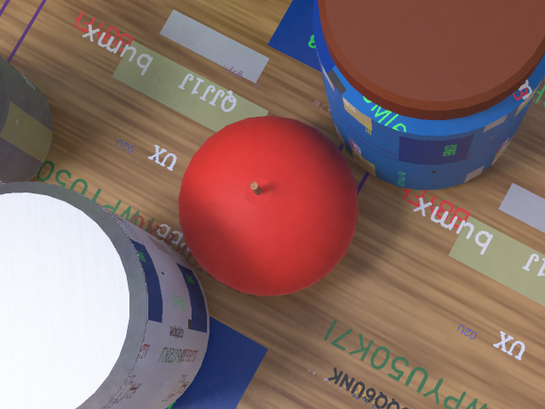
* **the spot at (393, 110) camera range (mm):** 292
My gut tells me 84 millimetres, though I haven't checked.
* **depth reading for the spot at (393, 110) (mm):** 292
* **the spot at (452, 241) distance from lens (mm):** 389
